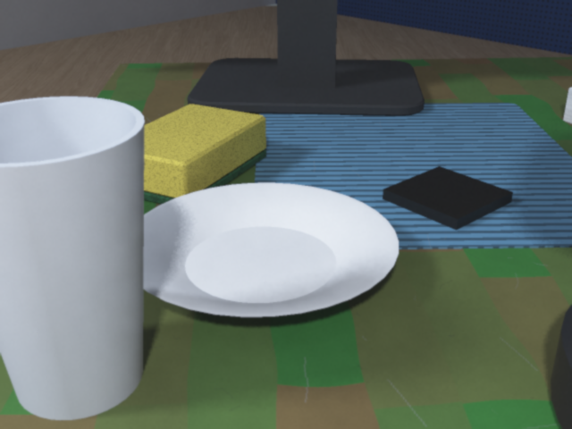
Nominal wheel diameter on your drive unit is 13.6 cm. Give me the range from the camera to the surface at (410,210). 44.4 cm.
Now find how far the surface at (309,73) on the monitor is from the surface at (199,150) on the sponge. 24.1 cm.
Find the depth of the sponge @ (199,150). 45.1 cm.
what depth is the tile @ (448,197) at 44.6 cm.
